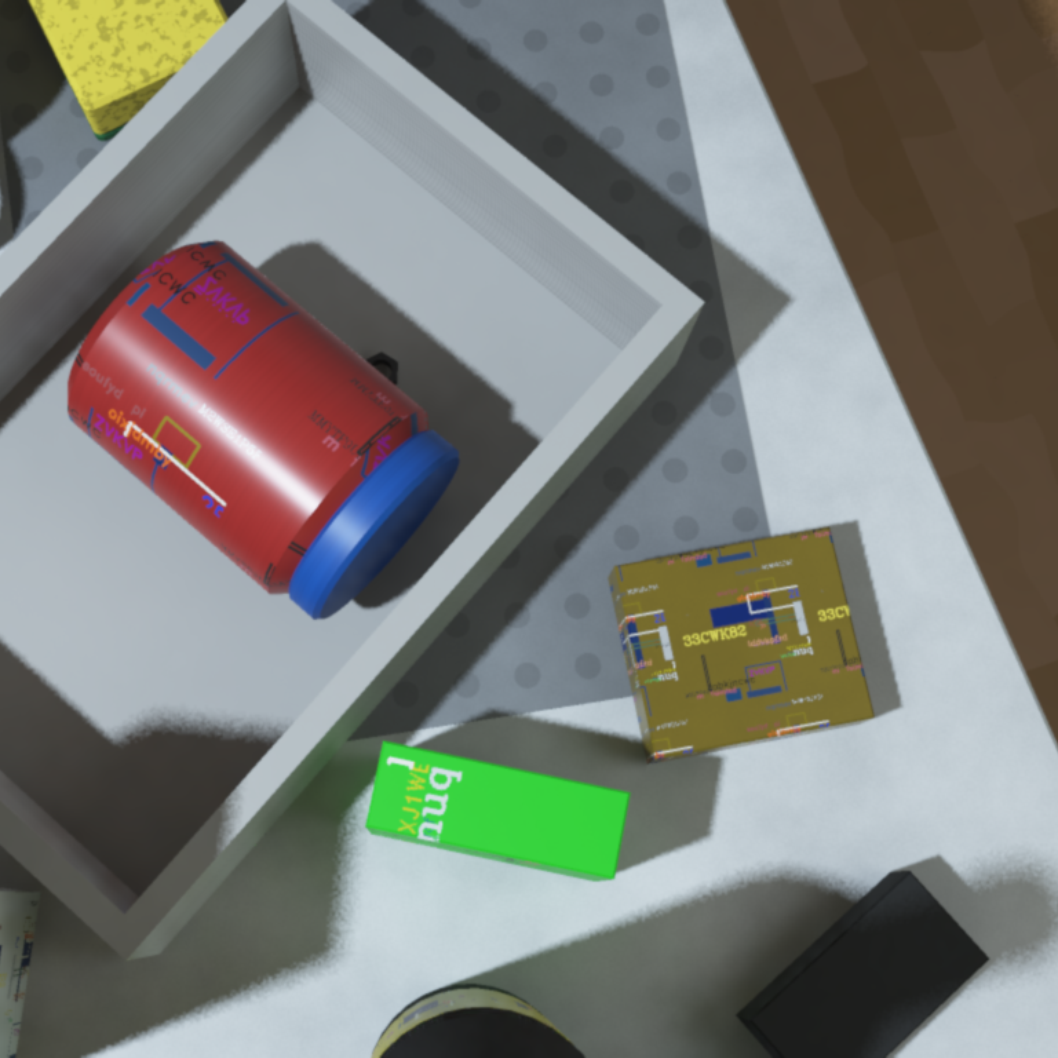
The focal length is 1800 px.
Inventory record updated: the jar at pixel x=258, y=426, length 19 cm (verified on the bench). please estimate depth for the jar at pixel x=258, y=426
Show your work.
Actual size ≈ 19.0 cm (from the question)
Opposite edges: (113, 301), (400, 548)
Apparent size = √((400 - 113)² + (548 - 301)²) = 379 px
Depth = focal length × actual size / apparent size = 1800 × 19.0 / 379 = 90.2 cm
